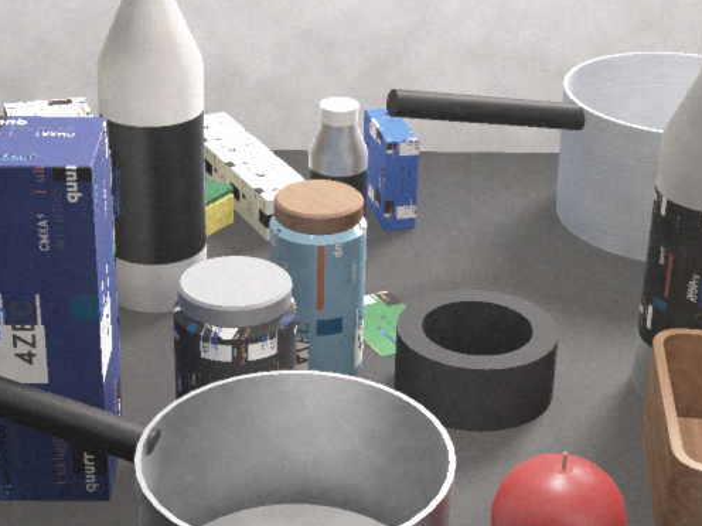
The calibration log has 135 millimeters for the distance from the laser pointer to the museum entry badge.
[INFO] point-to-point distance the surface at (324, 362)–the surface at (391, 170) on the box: 265 millimeters.
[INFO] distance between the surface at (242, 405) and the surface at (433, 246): 399 millimeters.
